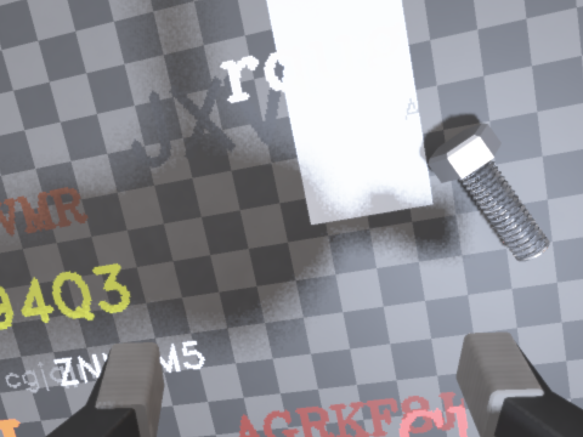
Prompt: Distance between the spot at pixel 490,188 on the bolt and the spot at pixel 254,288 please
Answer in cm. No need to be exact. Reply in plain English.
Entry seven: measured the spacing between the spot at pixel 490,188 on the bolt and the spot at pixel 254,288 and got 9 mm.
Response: It looks closer to 9 cm, so I'd double-check that 9 mm.

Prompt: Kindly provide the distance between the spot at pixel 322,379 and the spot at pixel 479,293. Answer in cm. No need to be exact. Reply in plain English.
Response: Roughly 7 cm.

